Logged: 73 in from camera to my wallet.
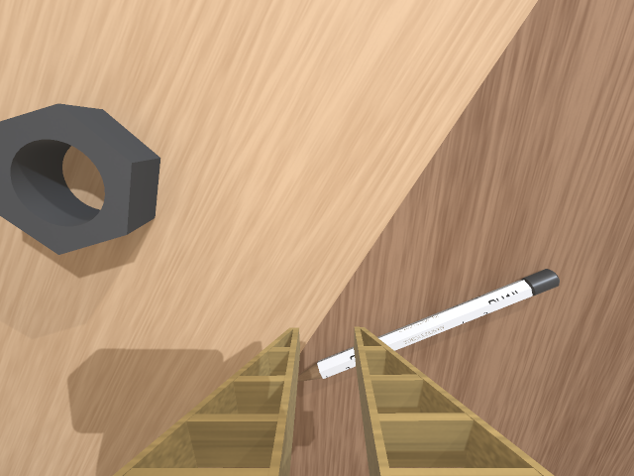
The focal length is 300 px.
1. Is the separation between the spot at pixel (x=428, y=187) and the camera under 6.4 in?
yes
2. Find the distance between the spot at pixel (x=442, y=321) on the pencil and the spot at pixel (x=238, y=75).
about 4.9 in
